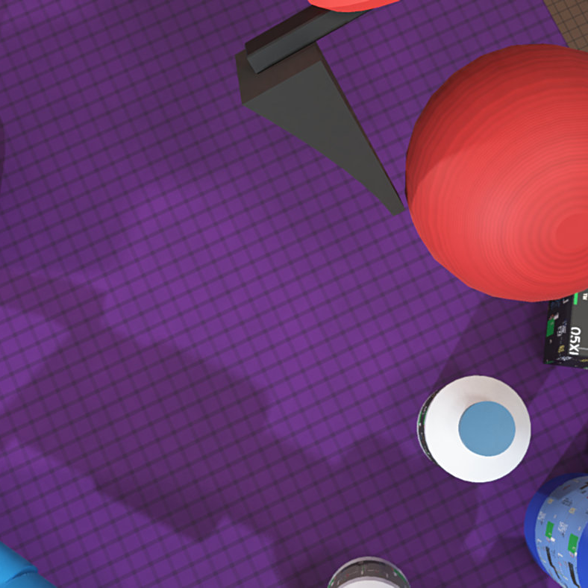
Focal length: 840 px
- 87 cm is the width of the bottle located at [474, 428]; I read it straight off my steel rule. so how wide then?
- Roughly 6.4 cm. The 87 cm figure must have the wrong number or unit.
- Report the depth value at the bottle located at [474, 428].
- 45.5 cm.
